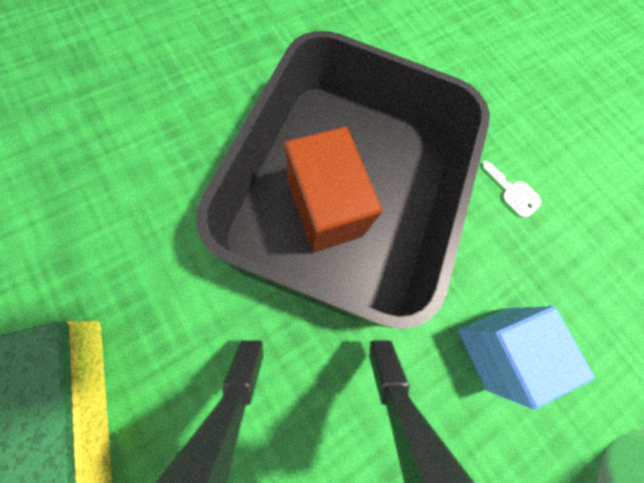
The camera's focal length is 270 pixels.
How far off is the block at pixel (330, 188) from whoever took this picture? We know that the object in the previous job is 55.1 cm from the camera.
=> 12.3 cm, roughly.
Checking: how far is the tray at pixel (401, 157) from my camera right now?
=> I'd say 18 cm.
